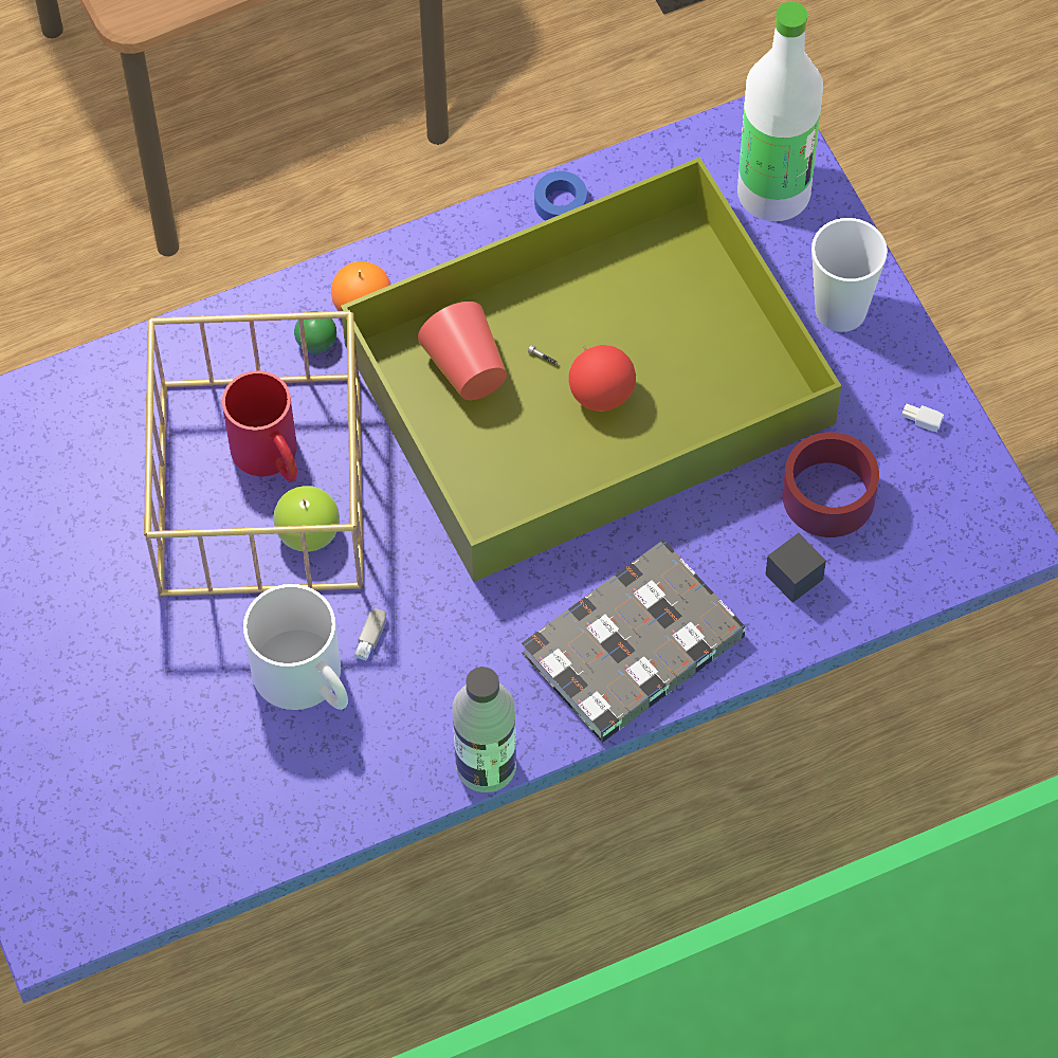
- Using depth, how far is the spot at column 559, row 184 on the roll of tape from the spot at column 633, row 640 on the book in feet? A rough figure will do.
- 2 feet.
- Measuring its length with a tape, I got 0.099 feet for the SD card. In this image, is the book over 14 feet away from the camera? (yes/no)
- No.
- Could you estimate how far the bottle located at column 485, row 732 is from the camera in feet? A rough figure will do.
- 10 feet.
